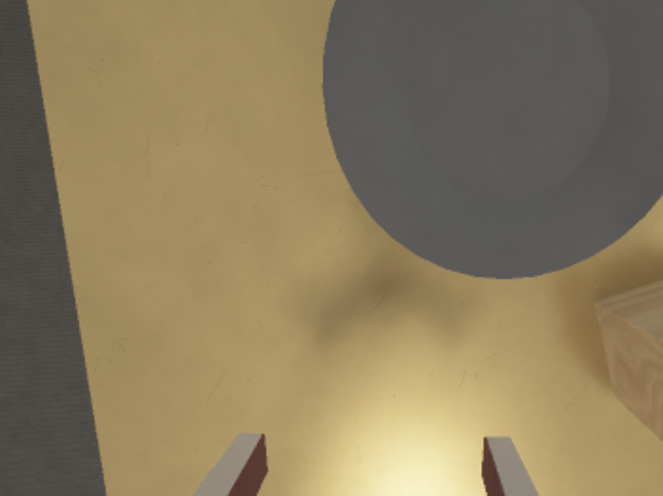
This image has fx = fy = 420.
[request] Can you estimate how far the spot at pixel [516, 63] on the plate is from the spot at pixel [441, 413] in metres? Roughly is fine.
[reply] 0.18 metres
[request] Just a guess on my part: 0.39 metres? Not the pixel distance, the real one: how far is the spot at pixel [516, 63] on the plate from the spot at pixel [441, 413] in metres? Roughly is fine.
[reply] The distance is about 0.18 metres.
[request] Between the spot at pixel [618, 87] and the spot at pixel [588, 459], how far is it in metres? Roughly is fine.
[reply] Looks like 0.19 metres.
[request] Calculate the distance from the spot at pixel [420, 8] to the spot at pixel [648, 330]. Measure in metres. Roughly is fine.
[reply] Roughly 0.16 metres in a straight line.
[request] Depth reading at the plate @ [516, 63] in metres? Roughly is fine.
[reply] It's 0.19 metres away.
